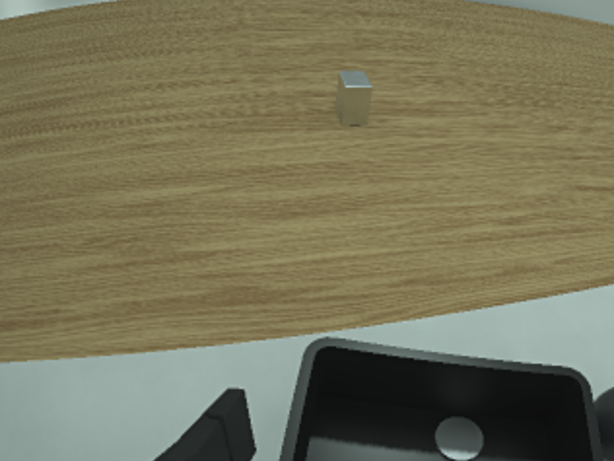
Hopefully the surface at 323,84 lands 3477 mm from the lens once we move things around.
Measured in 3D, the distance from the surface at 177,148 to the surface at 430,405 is 2032 mm.
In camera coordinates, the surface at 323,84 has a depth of 2587 mm.
